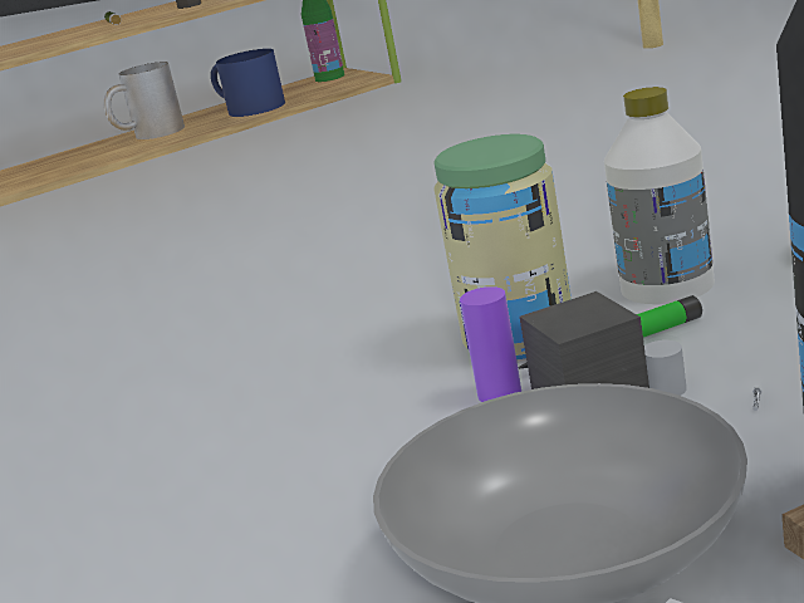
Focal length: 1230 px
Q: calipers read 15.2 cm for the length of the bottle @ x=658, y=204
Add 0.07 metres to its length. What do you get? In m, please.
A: It works out to 0.222 metres.
